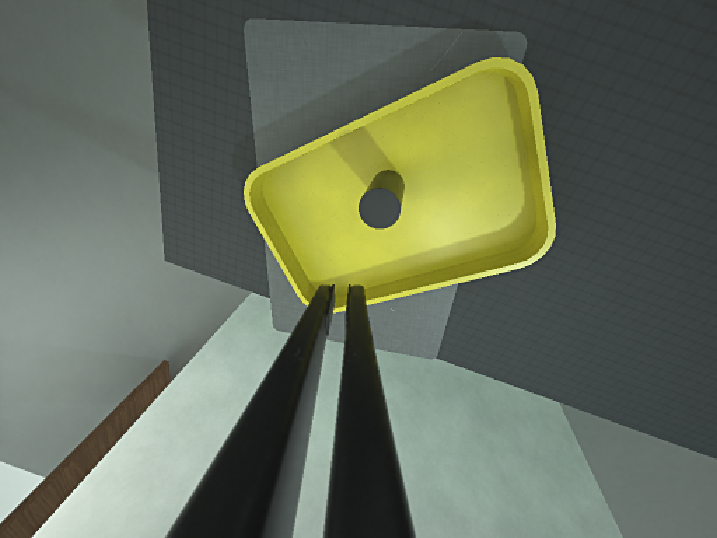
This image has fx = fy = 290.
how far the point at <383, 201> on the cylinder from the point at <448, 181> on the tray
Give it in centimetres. Roughly 10.2 centimetres in a straight line.
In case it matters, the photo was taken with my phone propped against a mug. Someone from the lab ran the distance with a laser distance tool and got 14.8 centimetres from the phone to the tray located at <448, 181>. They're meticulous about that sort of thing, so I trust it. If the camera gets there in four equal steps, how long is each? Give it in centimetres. That would be 3.7 centimetres.
